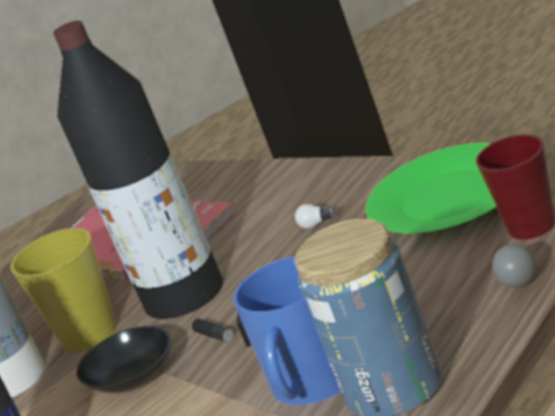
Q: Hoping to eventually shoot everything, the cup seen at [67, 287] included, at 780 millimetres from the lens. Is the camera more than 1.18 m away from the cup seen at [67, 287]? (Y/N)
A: Y.
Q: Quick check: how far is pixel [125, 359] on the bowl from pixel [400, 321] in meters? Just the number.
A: 0.37
